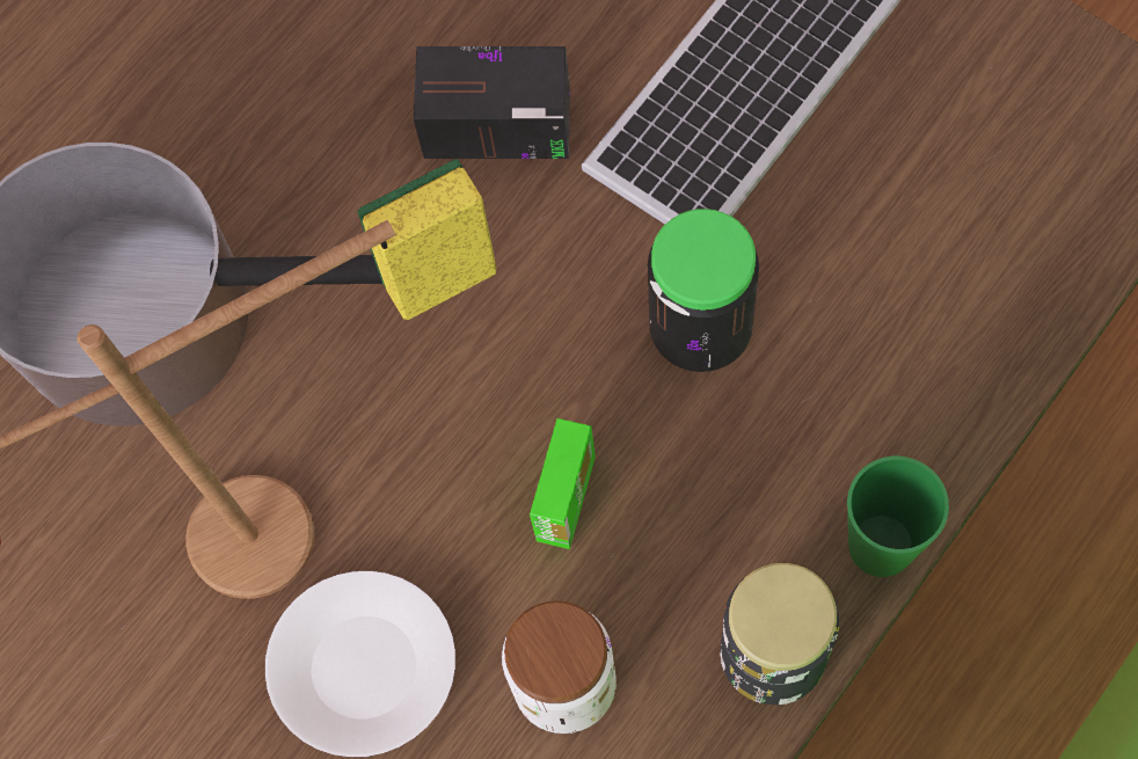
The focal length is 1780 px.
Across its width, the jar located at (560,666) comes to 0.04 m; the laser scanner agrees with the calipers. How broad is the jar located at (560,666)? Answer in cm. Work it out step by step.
True size ≈ 4.0 cm (your figure)
There's nothing to calculate: the width is 4.0 cm.
